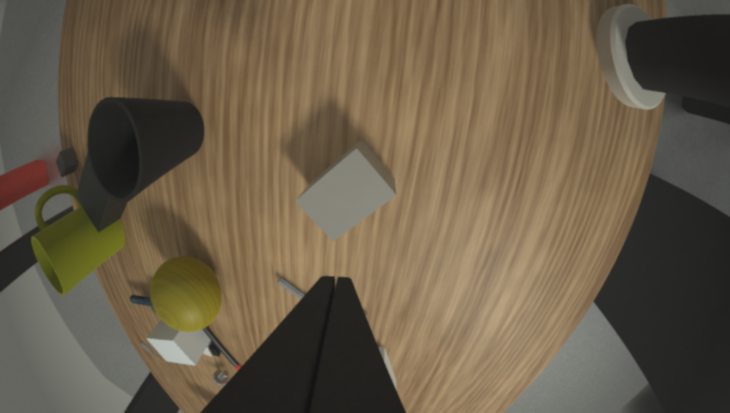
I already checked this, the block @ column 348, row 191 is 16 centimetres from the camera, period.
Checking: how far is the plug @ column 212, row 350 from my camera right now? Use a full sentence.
The depth of the plug @ column 212, row 350 is 28.3 centimetres.
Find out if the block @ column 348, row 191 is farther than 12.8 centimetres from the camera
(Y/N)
Y
